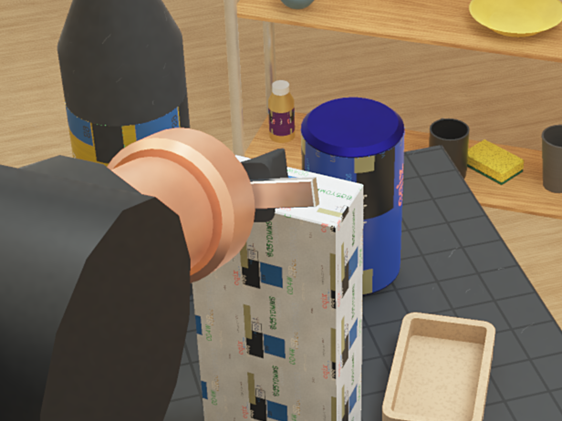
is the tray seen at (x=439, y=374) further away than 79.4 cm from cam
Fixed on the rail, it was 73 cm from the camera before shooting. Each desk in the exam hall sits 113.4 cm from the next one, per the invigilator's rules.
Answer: No.
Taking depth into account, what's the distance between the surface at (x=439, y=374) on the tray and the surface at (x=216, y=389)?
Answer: About 13.2 cm.
